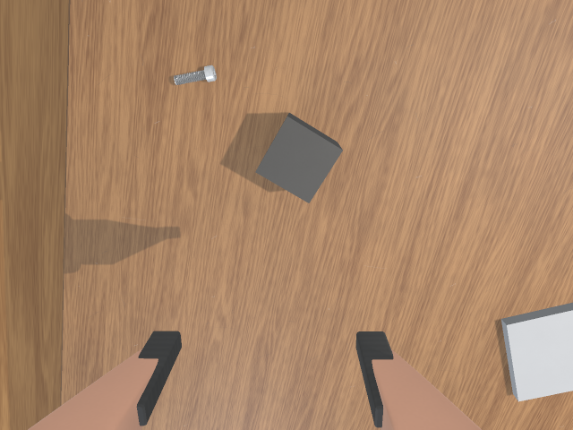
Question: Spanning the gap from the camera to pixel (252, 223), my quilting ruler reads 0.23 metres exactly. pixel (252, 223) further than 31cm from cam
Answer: Nope.

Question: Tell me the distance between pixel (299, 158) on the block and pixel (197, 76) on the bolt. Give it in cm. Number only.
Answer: 7

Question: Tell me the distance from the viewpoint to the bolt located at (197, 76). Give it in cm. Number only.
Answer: 20

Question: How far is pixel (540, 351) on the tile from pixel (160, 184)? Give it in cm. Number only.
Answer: 25.5

